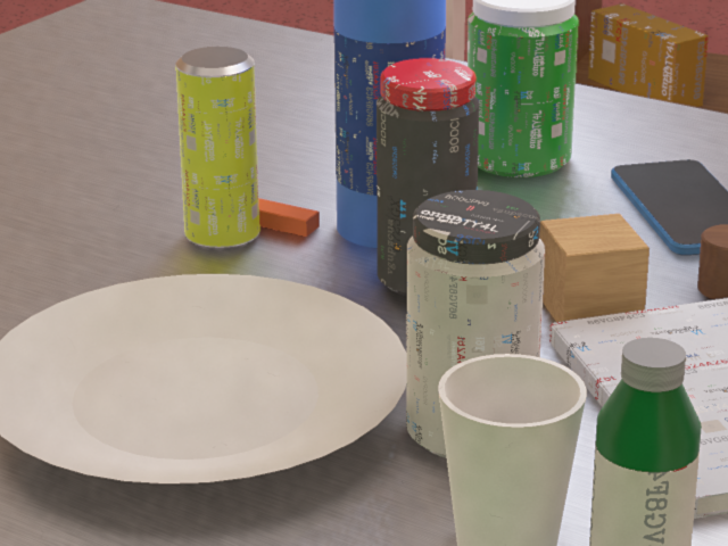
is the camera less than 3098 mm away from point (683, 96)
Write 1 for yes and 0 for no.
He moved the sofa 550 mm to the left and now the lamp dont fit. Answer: 1
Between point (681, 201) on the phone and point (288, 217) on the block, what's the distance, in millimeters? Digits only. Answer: 286
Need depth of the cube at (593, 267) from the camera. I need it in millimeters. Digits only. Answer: 1134
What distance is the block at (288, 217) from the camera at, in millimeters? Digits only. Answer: 1282
